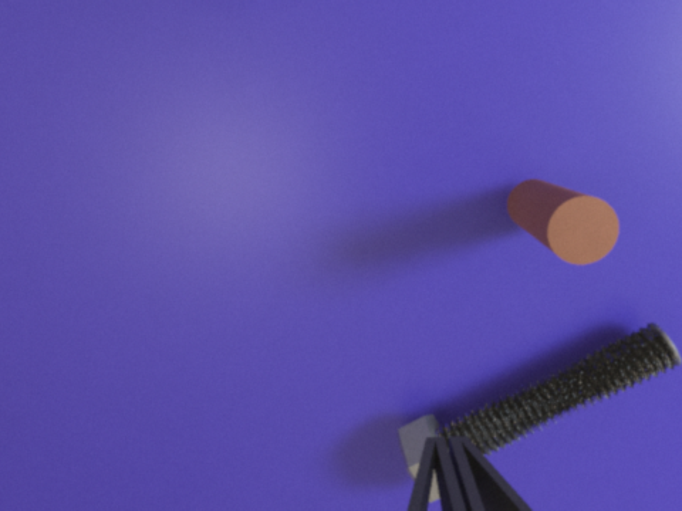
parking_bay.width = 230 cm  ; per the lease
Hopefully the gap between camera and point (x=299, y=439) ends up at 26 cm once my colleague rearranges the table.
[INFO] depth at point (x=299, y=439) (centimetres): 25
